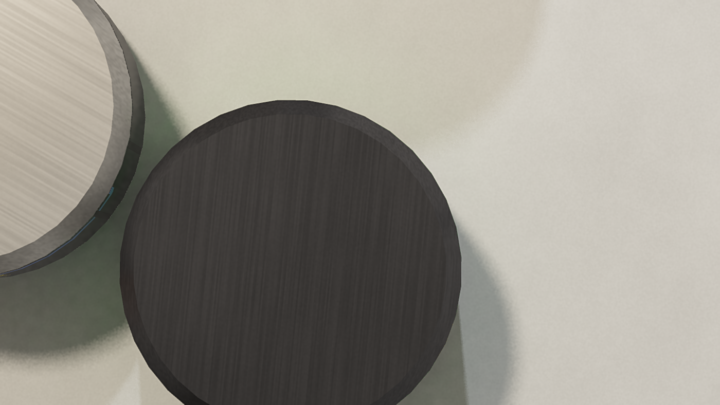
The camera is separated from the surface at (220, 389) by 41.3 centimetres.
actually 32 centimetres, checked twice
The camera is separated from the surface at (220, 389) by 32 centimetres.
